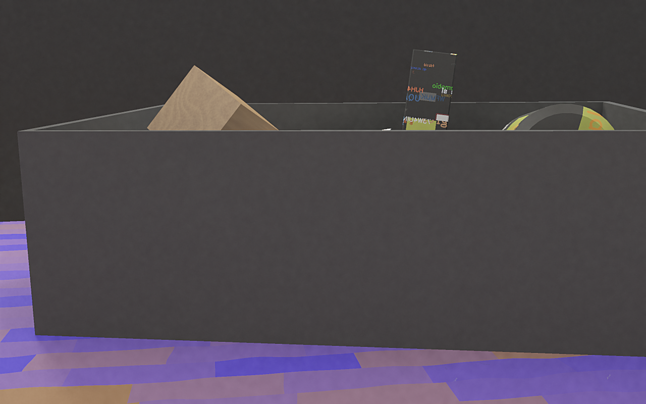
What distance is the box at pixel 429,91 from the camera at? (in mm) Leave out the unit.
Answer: 528
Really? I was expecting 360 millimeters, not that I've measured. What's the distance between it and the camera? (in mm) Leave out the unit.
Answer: 528
